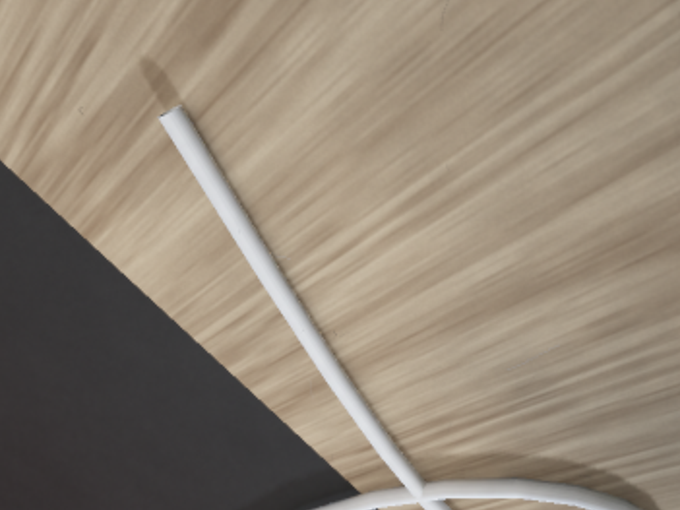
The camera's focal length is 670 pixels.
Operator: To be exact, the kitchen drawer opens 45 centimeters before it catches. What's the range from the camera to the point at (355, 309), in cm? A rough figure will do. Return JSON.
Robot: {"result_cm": 16}
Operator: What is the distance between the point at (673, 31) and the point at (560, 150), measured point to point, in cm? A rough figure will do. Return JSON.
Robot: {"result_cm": 3}
